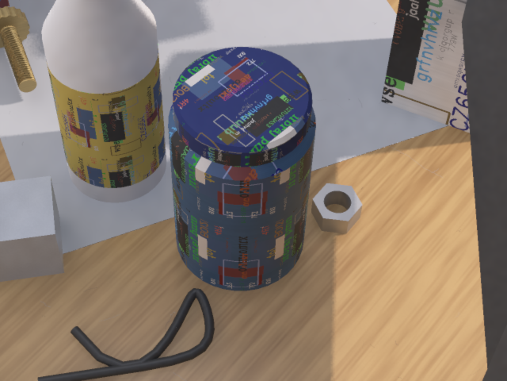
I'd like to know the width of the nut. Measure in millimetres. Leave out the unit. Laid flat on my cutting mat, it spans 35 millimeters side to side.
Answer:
35
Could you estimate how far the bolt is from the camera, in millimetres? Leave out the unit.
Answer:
841
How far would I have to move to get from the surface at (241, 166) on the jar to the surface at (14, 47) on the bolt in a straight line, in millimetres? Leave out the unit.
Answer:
301
